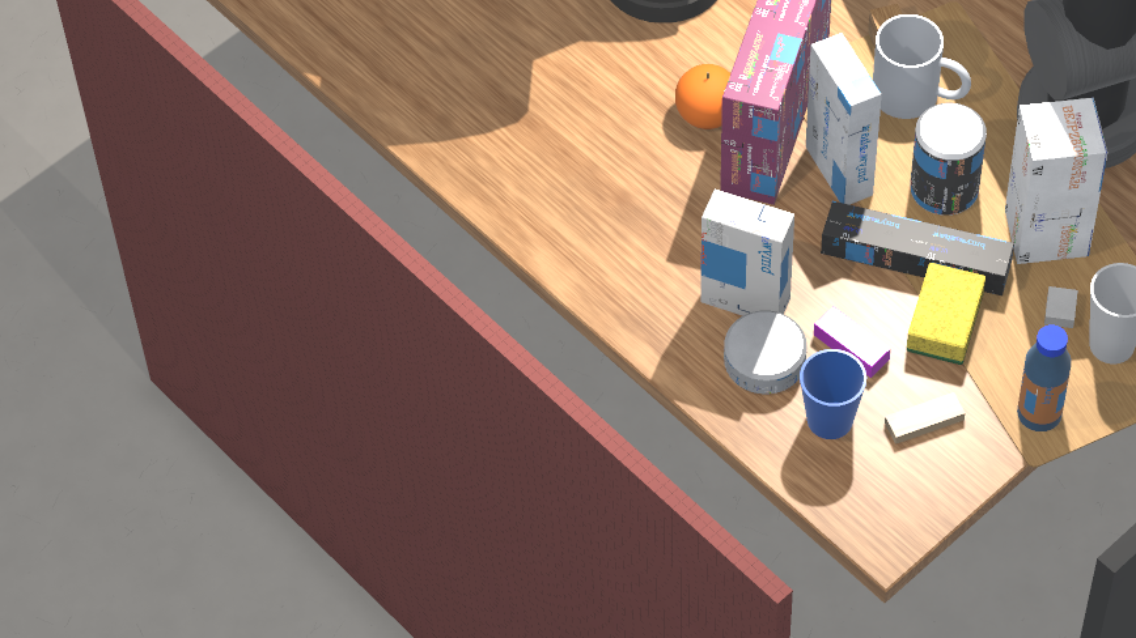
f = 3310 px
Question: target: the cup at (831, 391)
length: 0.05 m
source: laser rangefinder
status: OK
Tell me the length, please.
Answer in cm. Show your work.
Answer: Actual size = 5.0 cm, as given
There's nothing to calculate: the length is 5.0 cm.
